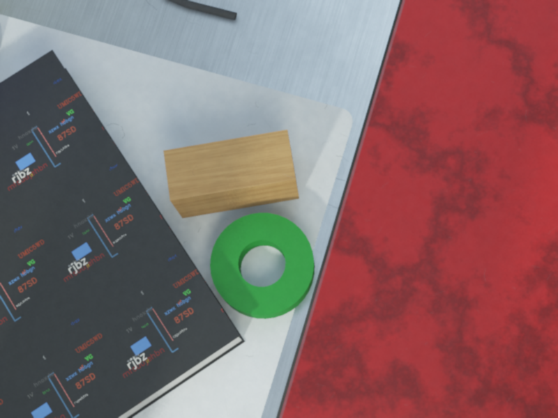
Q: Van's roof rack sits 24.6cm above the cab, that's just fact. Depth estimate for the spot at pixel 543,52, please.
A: 144.5cm
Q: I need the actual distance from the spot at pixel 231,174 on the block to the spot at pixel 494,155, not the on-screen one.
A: 82.9cm
